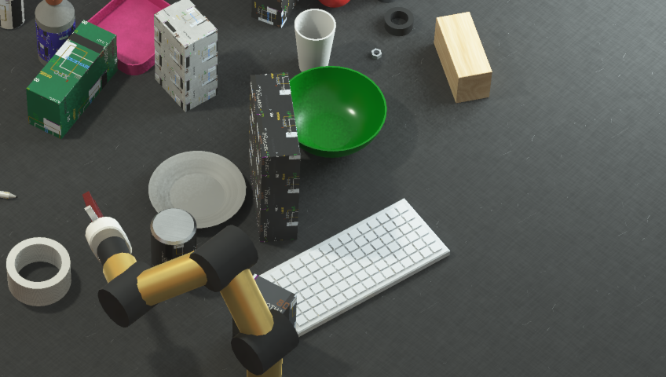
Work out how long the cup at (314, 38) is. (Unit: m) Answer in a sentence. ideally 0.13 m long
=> The span of the cup at (314, 38) along its longest direction is 0.1 m.
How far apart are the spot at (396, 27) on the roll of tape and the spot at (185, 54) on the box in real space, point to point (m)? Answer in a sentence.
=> From the spot at (396, 27) on the roll of tape to the spot at (185, 54) on the box it is 0.42 m.
